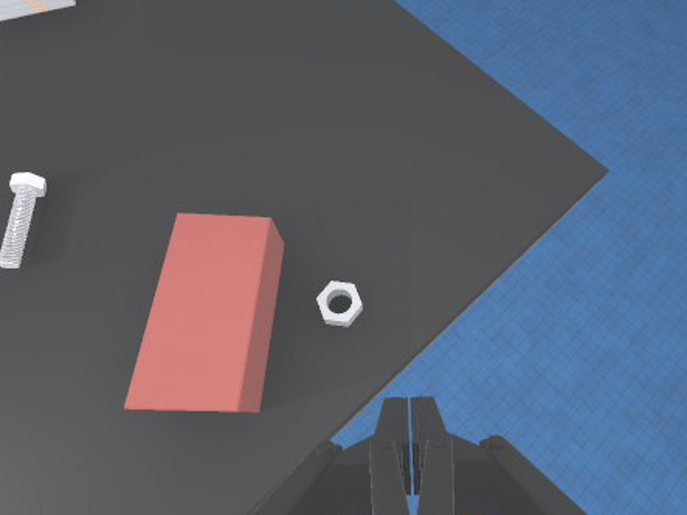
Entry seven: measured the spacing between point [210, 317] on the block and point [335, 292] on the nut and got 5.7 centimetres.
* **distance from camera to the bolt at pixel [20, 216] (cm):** 21.9
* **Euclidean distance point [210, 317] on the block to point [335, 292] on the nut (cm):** 5.7
